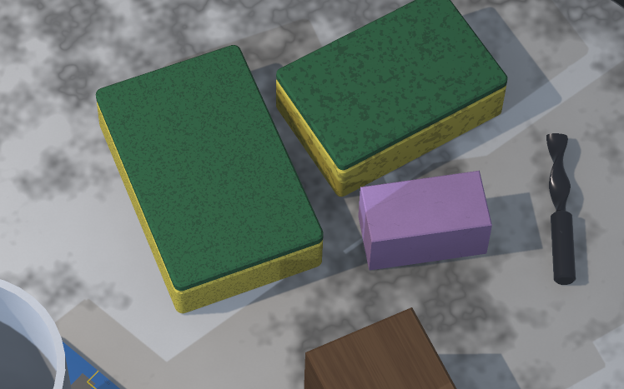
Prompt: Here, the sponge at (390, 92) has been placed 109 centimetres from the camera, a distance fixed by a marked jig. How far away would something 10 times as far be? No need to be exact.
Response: 1090 centimetres

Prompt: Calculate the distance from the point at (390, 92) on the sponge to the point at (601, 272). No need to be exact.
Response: about 13 centimetres

